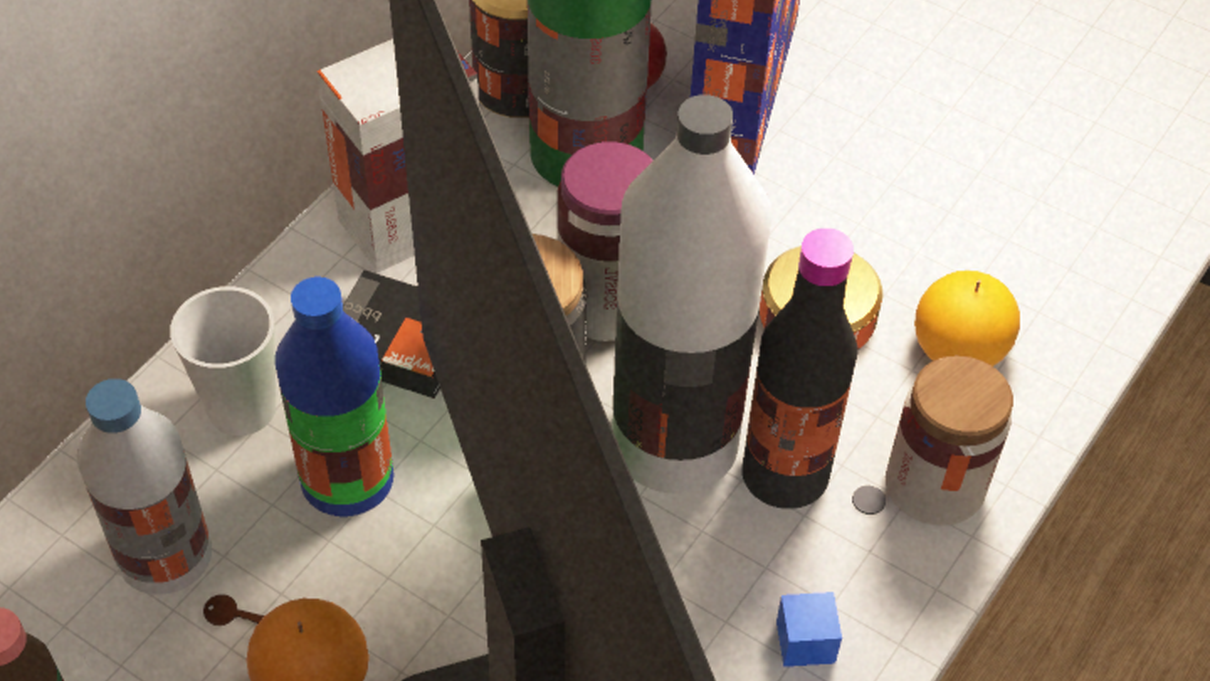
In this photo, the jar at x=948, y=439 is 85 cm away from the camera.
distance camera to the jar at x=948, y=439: 85 cm
